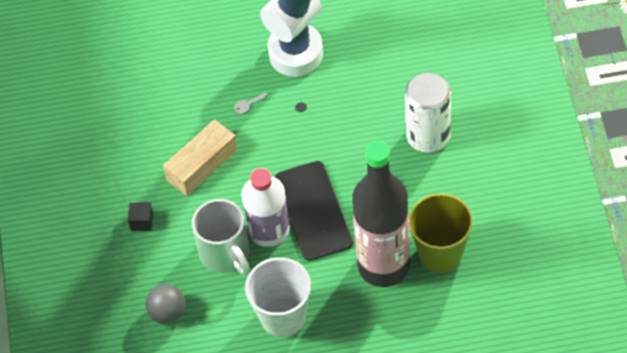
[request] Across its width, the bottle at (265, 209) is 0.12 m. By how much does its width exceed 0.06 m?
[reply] It works out to 0.06 m.
